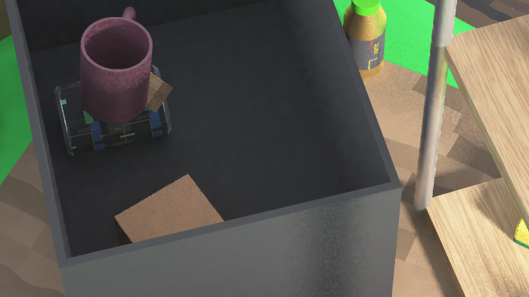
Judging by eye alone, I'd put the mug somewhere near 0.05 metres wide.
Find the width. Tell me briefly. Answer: 0.07 metres wide.
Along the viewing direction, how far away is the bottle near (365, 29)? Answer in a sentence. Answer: Its depth is about 1.58 metres.
